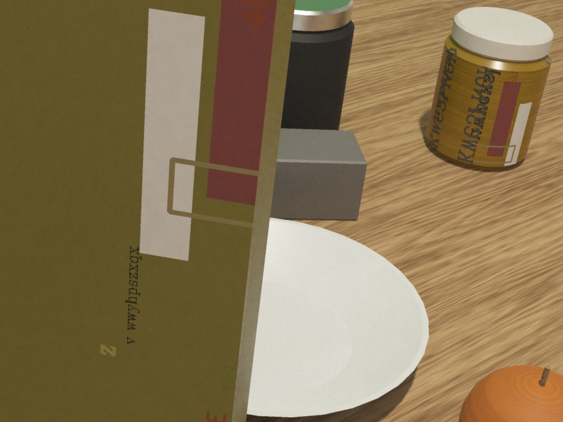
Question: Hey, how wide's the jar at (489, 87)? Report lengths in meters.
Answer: 0.074 m

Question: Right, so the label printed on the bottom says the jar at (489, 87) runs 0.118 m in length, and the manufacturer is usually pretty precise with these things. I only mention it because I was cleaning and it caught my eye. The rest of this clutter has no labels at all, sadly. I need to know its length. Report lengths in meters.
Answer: 0.118 m

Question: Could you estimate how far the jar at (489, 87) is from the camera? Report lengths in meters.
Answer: 0.683 m

